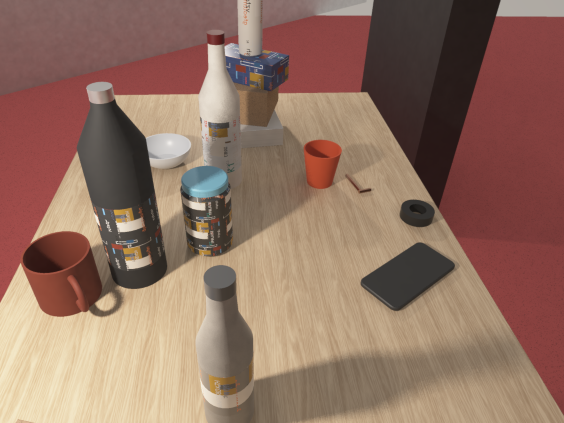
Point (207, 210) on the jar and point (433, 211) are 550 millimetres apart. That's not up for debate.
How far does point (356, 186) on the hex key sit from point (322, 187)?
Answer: Roughly 90 millimetres
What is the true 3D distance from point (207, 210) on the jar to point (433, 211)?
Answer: 550 millimetres
